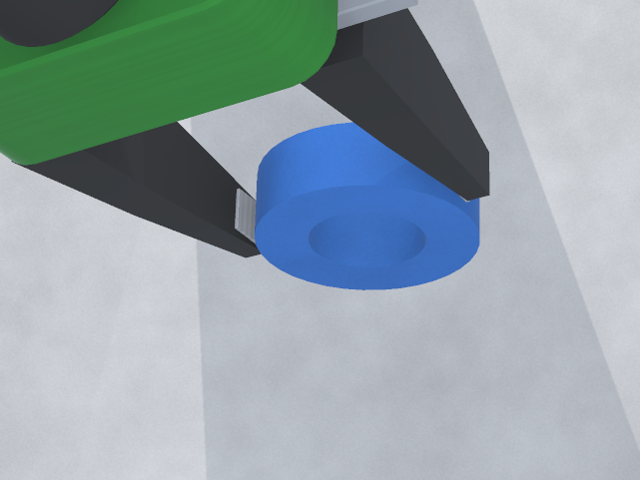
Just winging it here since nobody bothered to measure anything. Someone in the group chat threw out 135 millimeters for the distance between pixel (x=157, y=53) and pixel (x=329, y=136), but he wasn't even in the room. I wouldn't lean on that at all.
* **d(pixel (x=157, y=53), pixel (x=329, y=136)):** 99 millimeters
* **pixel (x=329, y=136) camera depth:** 562 millimeters
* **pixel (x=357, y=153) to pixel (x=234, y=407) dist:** 371 millimeters
